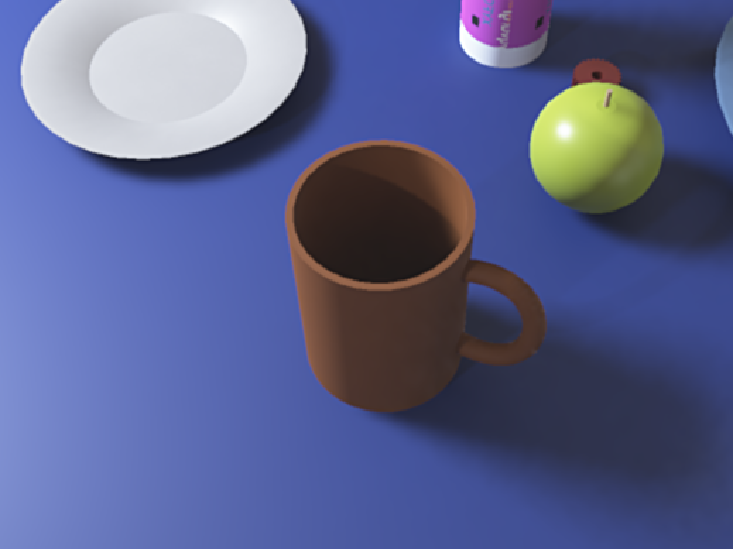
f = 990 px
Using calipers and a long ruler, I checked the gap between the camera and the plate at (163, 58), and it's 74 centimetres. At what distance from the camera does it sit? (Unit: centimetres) That's 74 centimetres.
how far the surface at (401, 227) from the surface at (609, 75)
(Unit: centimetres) It comes to 22 centimetres.
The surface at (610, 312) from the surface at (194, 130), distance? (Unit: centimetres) I get 31 centimetres.
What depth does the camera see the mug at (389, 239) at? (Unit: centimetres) It's 59 centimetres away.
